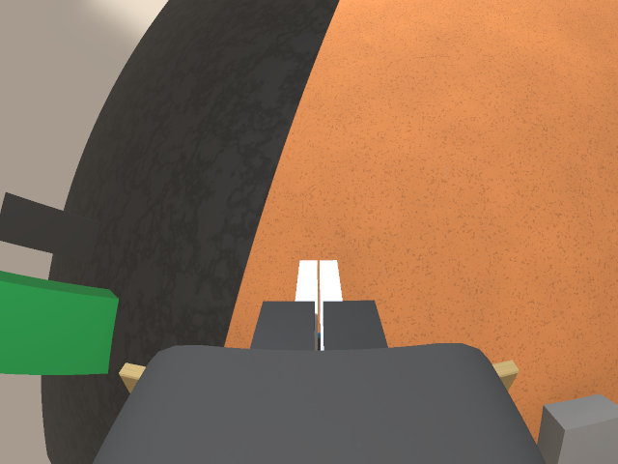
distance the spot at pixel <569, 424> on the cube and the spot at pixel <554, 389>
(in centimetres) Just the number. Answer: 3.3
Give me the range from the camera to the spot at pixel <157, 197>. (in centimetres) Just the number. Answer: 184.4
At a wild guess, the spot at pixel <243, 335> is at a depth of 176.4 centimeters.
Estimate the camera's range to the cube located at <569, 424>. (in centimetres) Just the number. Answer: 7.2
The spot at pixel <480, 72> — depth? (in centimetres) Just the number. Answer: 15.7
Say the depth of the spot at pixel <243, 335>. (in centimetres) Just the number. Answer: 19.3
